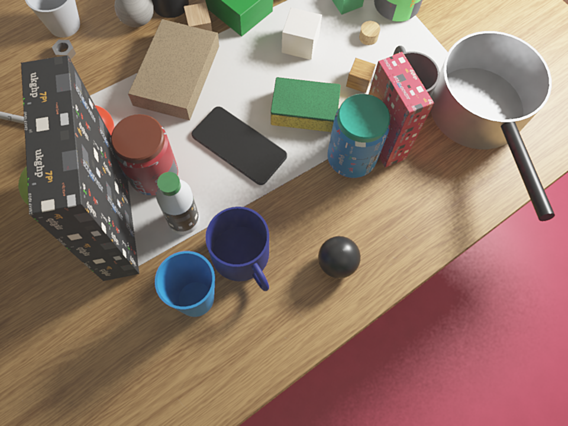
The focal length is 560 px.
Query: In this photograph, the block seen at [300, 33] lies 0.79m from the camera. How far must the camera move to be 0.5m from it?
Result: 0.29m.
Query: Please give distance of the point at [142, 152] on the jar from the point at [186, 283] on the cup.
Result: 0.17m.
